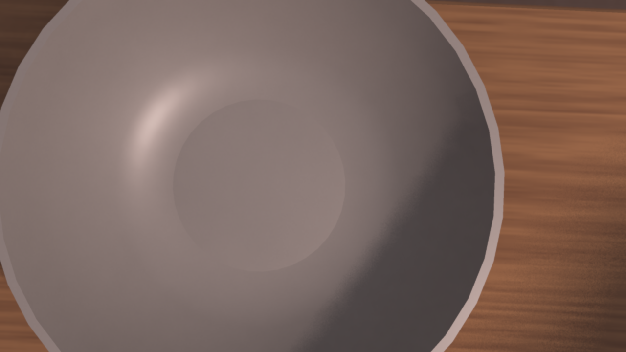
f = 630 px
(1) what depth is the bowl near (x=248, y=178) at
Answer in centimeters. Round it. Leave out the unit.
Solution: 25
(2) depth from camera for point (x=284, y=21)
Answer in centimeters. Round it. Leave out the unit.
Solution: 23
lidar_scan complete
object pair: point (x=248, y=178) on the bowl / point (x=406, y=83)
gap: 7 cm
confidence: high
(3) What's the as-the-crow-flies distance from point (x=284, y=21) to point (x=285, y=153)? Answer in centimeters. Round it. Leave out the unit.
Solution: 5
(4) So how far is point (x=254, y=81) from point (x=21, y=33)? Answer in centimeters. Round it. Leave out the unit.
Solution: 9
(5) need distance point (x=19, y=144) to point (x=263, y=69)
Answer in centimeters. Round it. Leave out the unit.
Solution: 9
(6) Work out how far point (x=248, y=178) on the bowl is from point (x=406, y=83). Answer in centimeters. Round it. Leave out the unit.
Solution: 7
